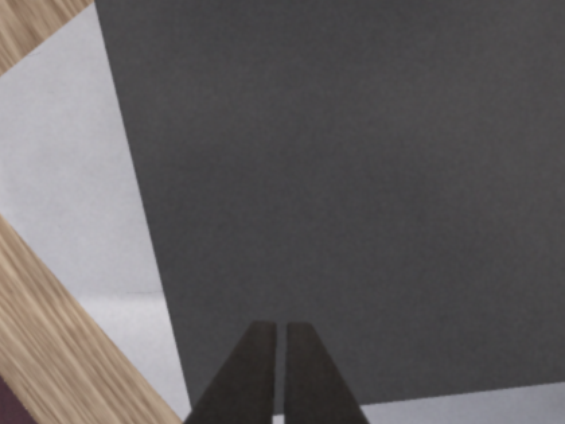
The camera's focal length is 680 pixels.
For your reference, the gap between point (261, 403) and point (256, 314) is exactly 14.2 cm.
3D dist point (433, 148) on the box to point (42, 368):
23.9 cm
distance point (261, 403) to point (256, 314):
14.2 cm
